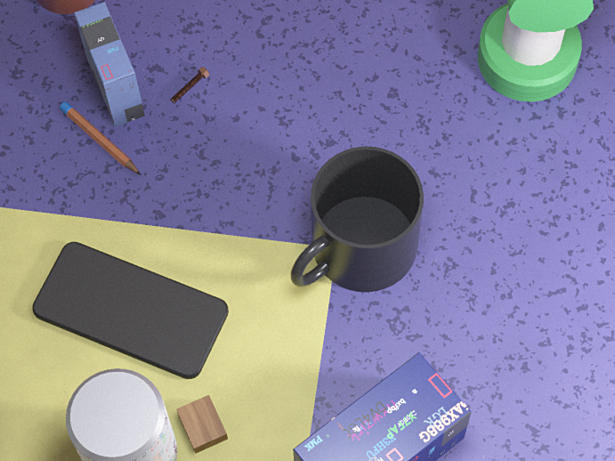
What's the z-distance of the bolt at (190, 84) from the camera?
136.8 cm
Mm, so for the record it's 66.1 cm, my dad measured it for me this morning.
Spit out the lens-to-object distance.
66.1 cm
